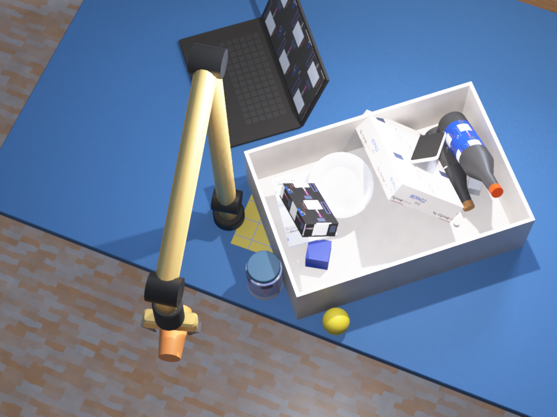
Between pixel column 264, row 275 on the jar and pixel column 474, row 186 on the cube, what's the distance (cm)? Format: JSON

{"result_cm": 60}

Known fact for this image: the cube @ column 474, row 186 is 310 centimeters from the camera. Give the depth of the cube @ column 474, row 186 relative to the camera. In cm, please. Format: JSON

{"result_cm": 310}

